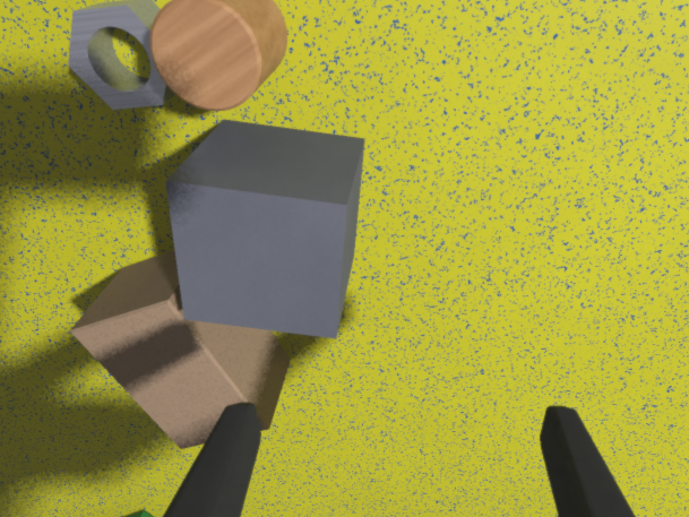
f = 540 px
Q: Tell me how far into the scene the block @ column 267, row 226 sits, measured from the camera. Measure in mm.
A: Roughly 137 mm from the viewpoint.
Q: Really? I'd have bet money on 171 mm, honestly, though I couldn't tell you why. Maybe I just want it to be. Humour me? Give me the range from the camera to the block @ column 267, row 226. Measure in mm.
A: Approximately 137 mm.
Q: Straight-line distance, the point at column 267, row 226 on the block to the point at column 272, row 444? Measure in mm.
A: Looks like 155 mm.
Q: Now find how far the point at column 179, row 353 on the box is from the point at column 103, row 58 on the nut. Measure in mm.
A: That's roughly 90 mm.
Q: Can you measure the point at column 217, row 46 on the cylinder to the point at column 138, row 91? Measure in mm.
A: Close to 38 mm.
